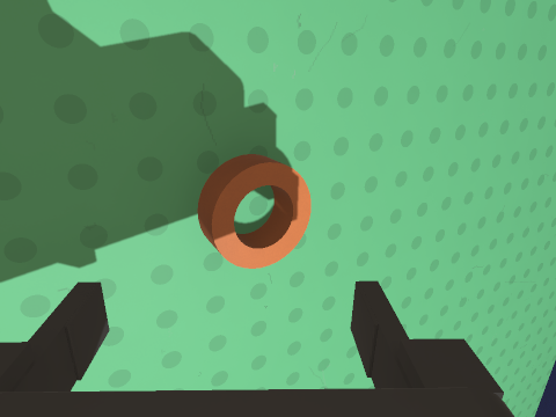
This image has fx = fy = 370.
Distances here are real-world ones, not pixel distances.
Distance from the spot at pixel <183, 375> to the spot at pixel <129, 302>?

6 cm

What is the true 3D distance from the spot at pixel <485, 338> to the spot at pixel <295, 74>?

36.3 cm

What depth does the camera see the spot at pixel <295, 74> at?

17.9 cm

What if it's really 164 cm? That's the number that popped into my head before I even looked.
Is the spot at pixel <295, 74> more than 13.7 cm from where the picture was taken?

Yes

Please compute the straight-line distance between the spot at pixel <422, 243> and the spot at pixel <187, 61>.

21.3 cm

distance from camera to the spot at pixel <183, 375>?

20.4 cm

